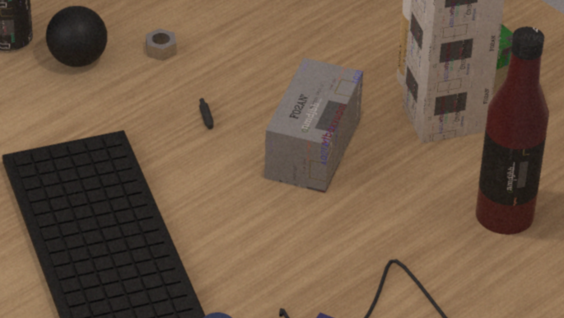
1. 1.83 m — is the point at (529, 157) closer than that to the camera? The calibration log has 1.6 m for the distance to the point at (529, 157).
Yep.
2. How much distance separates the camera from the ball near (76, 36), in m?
The camera is 1.76 m from the ball near (76, 36).
